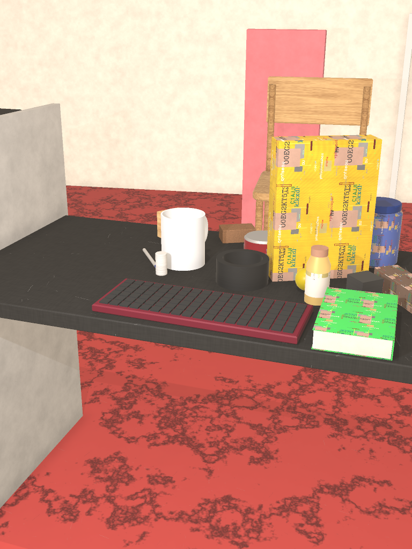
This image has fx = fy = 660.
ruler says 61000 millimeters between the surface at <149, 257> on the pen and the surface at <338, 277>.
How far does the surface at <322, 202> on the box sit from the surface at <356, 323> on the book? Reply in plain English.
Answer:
Somewhere around 292 millimeters.
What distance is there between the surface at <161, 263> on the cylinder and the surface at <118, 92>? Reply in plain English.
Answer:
About 3149 millimeters, straight-line.
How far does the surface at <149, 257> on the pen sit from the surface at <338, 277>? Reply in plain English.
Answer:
That 61000 millimeters doesn't fit this picture. I'd estimate 389 millimeters.
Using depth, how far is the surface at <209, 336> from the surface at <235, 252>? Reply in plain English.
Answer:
276 millimeters
